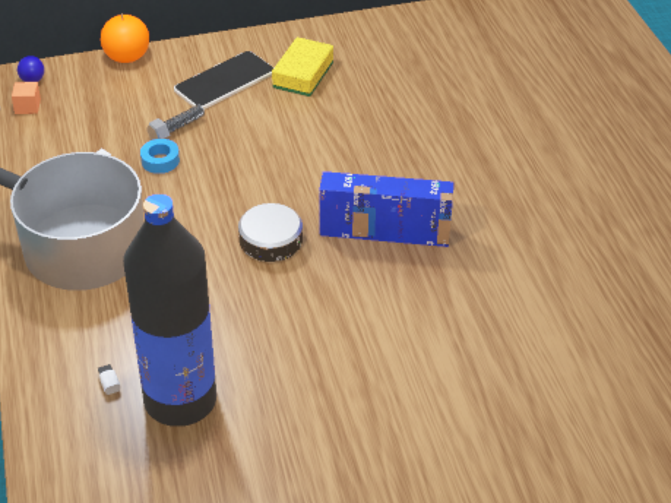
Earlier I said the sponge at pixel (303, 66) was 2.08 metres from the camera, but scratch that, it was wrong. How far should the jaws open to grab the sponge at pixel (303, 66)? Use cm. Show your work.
Distance from the camera ≈ 193.8 cm
Edge pixels: (285, 54), (321, 79)
Size in the image = √((321 - 285)² + (79 - 54)²) = 44 px
Focal length ≈ 1260 px
Real size = distance from the camera × size in the image / focal length = 193.8 × 44 / 1260 = 6.8 cm
